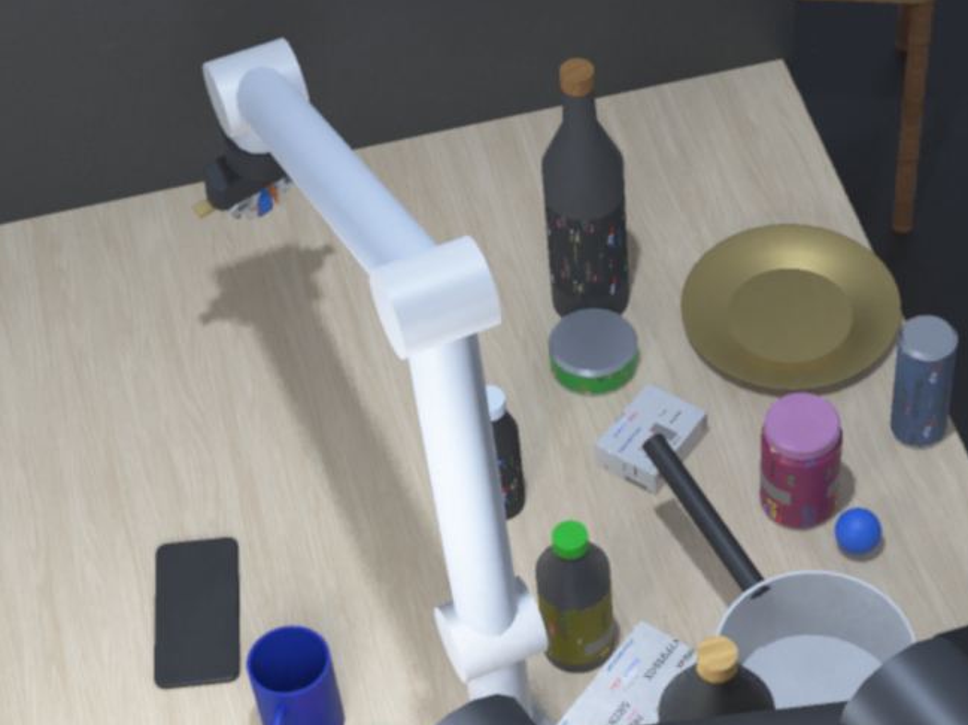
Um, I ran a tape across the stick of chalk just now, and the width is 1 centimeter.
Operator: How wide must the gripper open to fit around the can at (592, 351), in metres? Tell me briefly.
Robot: Somewhere near 0.08 m.
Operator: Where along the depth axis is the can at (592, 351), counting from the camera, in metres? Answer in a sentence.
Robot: It's roughly 2.26 m from the lens.
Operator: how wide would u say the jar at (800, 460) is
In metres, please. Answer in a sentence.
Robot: I'd put it at 0.07 m.
